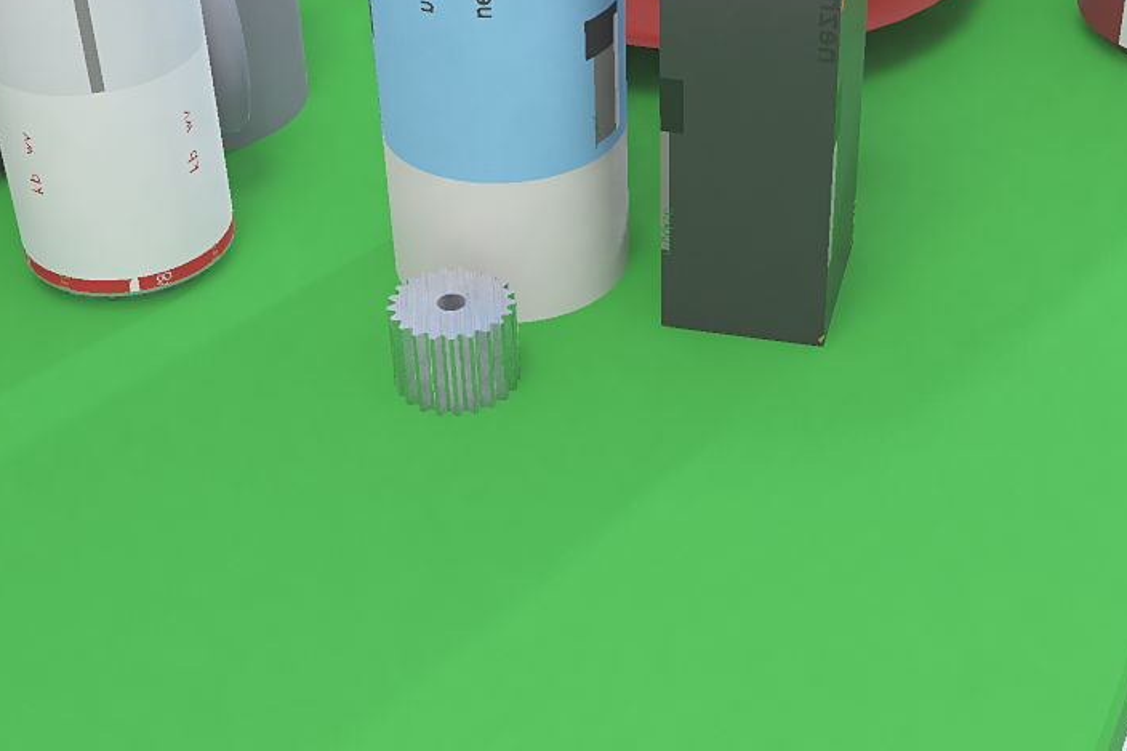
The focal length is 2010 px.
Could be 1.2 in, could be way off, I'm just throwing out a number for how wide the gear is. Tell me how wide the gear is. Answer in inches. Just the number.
1.1
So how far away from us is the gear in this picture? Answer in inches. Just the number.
17.8
